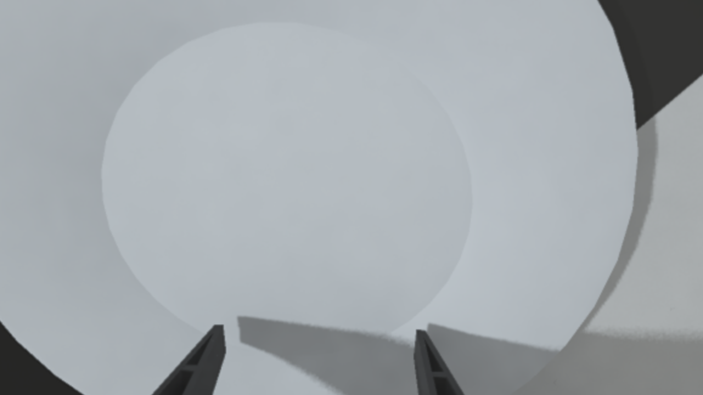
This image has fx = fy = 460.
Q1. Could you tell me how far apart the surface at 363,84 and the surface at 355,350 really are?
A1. 99 millimetres

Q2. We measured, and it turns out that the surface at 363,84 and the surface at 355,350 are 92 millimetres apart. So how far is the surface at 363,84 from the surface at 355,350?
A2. 92 millimetres

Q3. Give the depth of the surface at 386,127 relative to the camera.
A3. 128 millimetres

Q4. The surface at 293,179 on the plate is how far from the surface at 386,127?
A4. 31 millimetres

